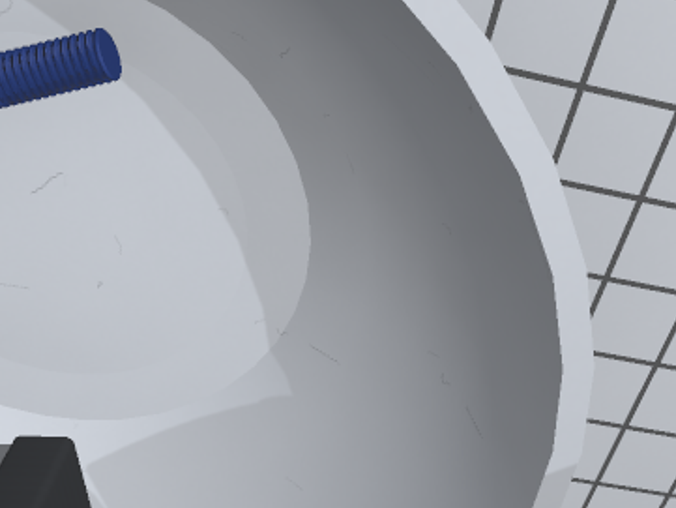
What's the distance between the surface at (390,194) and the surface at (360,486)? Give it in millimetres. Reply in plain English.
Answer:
Close to 43 millimeters.
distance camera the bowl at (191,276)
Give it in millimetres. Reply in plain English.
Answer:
Depth: 128 millimeters.
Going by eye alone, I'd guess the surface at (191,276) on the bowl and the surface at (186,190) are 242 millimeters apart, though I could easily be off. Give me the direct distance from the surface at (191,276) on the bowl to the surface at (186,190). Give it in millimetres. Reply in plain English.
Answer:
Approximately 13 millimeters.
